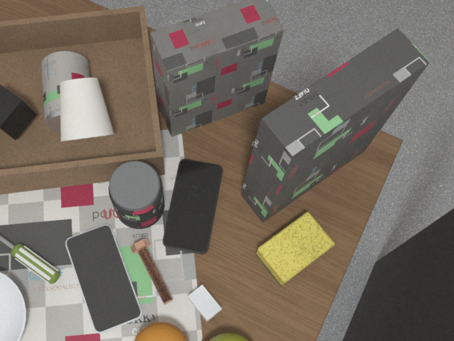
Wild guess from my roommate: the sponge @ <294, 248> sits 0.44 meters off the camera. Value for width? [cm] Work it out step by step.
Depth: about 84.5 cm
Opposite edges: (281, 230), (308, 265)
Span in pixels = sqrt((308 - 281)^2 + (265 - 230)^2) = 44 px
Focal length: about 580 px
True span = depth * span in pixels / focal length = 84.5 * 44 / 580 = 6.4 cm
